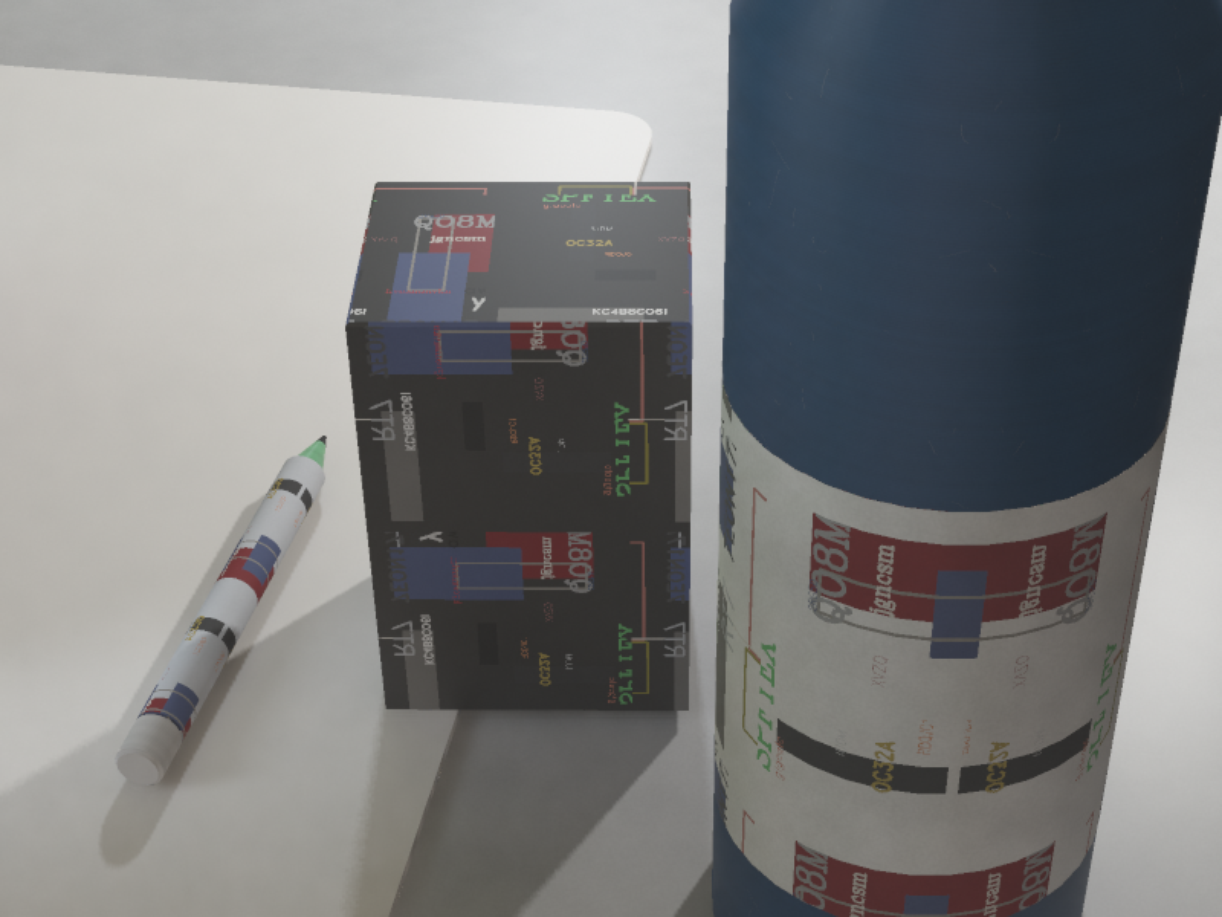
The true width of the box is 8 cm.
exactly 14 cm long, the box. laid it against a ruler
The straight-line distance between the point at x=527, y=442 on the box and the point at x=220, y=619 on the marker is 12 cm.
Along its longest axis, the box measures 14 cm.
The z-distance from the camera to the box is 53 cm.
